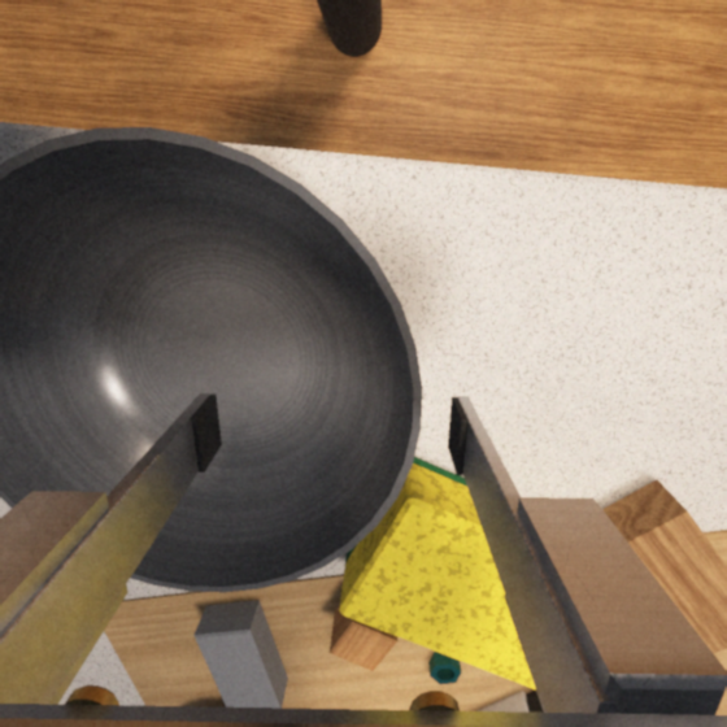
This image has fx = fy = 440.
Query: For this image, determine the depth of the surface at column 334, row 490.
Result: around 18.9 cm
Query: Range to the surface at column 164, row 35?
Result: around 73.9 cm
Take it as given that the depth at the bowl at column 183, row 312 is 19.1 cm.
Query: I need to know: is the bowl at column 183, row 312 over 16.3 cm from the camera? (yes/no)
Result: yes
